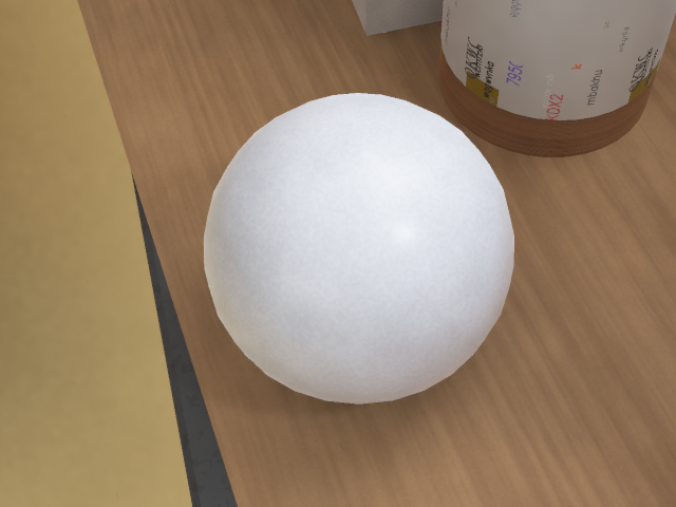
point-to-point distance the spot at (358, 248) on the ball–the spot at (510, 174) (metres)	0.099
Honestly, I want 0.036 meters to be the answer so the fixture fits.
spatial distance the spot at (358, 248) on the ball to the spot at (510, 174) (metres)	0.099
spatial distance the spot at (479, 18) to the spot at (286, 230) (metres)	0.092
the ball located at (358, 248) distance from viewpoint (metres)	0.19
